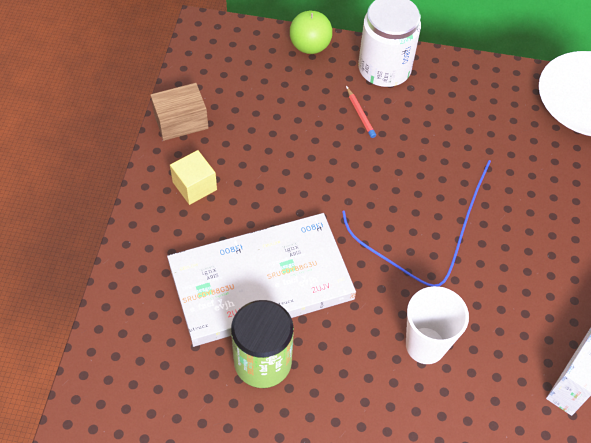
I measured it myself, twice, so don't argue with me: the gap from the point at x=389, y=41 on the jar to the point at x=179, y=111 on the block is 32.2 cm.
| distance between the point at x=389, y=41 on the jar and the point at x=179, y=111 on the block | 32.2 cm |
